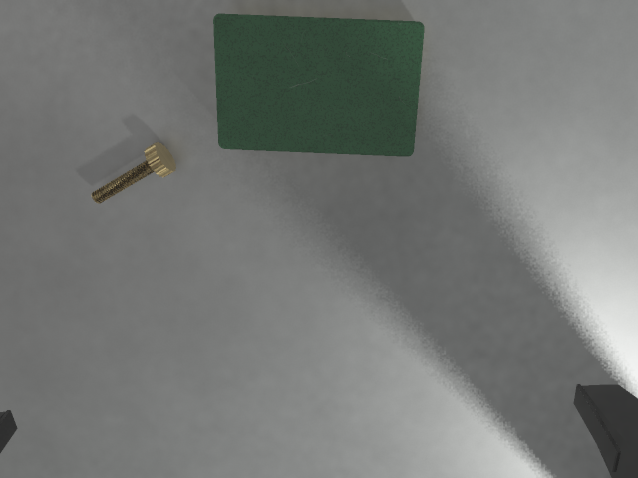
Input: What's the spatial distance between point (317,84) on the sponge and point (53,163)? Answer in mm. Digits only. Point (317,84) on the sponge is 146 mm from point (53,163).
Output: 146
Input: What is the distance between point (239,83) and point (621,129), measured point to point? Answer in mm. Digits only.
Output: 183
